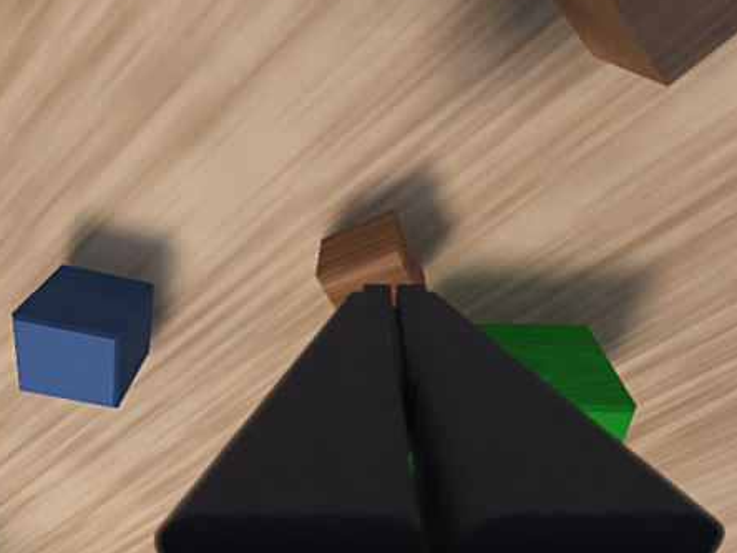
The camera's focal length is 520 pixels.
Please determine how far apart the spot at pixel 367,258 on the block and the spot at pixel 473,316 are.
6.1 centimetres or so.
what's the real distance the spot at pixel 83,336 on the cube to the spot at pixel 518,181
Roughly 14.2 centimetres in a straight line.
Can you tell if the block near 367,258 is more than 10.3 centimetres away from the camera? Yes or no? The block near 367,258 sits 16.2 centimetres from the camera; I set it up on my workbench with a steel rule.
Yes.
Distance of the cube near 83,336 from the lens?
That's 16.9 centimetres.
